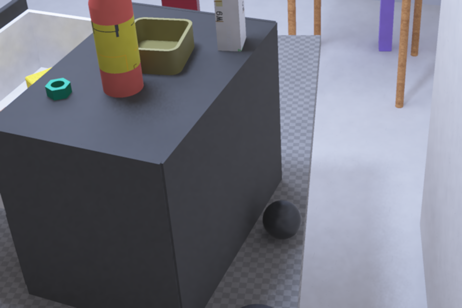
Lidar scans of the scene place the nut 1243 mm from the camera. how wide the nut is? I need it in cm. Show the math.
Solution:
Distance = 124.3 cm (given)
Endpoints: (46, 91), (70, 86)
Size in the image = √((70 - 46)² + (91 - 86)²) = 25 px
Focal length ≈ 810 px
Actual size = distance · size in the image / focal length = 124.3 · 25 / 810 = 3.8 cm
